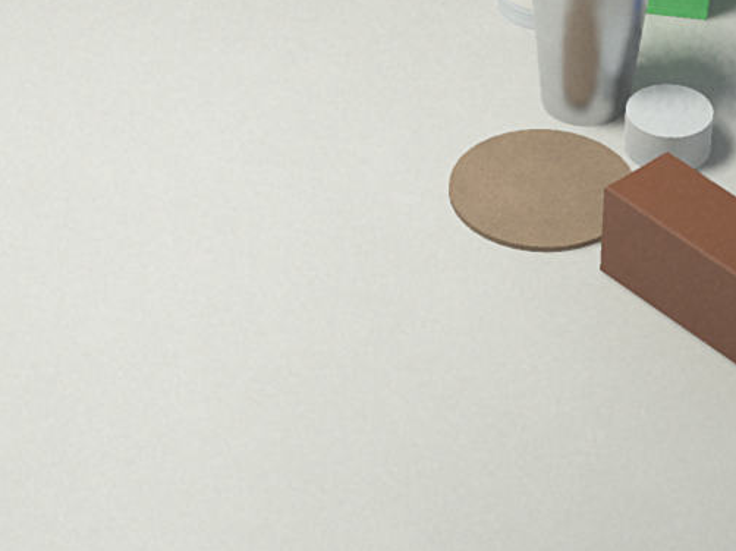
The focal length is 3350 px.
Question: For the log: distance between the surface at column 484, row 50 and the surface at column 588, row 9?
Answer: 0.13 m.

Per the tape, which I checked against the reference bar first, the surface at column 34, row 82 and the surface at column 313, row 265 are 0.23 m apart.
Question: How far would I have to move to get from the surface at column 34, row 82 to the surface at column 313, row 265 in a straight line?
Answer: 0.23 m.

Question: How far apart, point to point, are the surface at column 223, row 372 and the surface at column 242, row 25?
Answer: 0.31 m.

